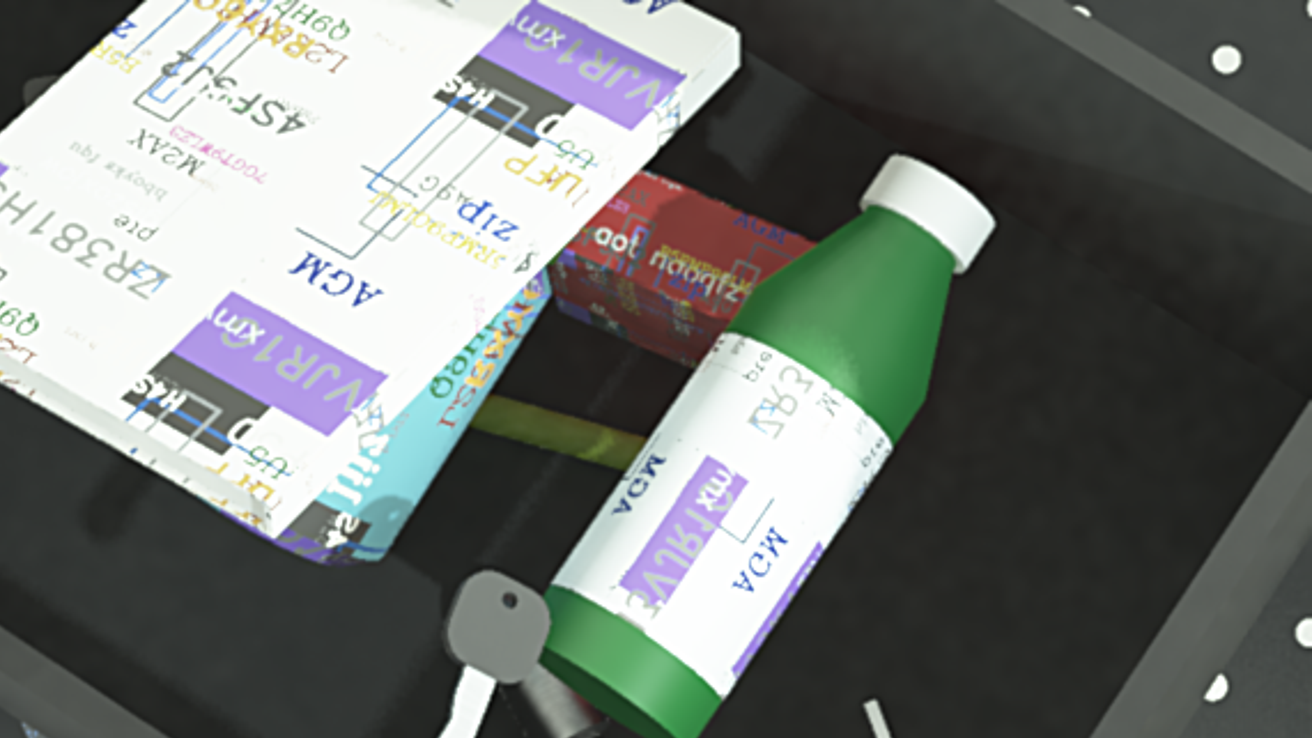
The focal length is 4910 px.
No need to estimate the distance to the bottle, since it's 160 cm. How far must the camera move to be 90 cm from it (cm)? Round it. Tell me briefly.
It works out to 70 cm.
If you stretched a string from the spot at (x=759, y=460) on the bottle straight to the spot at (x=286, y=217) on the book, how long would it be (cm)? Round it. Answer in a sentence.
Going straight from the spot at (x=759, y=460) on the bottle to the spot at (x=286, y=217) on the book covers 17 cm.
